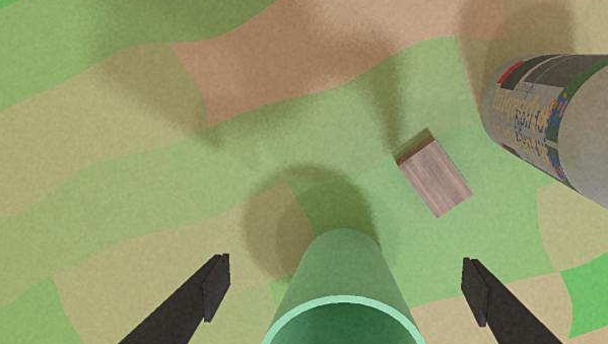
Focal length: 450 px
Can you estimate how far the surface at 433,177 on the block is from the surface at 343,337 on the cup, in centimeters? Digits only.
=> 9.9
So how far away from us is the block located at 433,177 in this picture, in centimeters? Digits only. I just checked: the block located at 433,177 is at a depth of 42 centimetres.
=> 42
